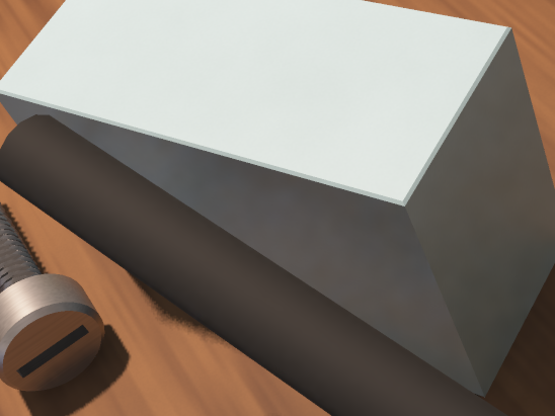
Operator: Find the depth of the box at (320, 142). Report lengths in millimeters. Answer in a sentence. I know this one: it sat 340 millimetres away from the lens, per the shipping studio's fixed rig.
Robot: Relative to the camera, the box at (320, 142) sits at a depth of 340 millimetres.
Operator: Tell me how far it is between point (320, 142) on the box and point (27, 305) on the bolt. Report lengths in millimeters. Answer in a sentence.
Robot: As the crow flies, point (320, 142) on the box to point (27, 305) on the bolt is 138 millimetres.
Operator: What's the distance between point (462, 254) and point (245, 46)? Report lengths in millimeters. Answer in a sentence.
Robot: As the crow flies, point (462, 254) to point (245, 46) is 89 millimetres.
